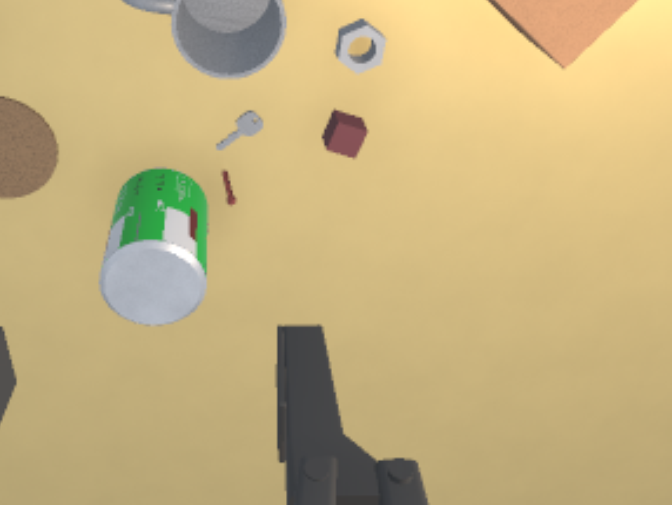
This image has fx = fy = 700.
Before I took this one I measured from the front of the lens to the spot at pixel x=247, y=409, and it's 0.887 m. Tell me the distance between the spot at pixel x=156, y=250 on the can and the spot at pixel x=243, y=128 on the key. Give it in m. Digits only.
0.16
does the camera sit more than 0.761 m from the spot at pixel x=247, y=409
Yes
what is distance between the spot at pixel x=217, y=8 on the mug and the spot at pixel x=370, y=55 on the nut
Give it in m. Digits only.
0.144
